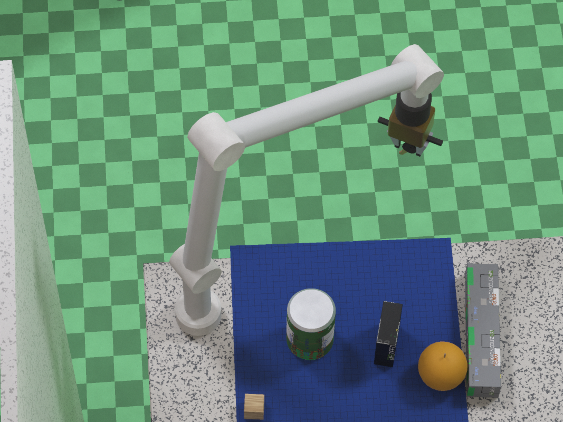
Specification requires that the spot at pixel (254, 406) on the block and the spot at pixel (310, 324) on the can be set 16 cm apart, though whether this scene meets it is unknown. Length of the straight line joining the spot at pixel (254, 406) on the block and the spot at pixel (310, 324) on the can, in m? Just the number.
0.15
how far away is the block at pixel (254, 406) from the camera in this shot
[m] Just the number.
3.07
